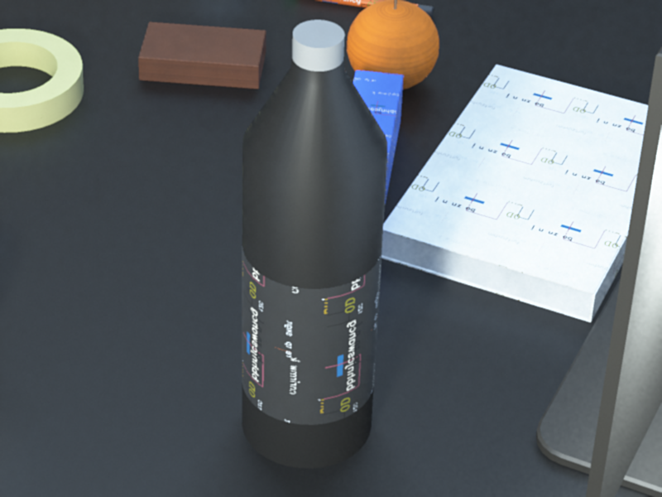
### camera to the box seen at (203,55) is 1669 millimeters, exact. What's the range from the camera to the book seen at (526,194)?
Around 1525 millimeters

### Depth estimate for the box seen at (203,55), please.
1669 millimeters

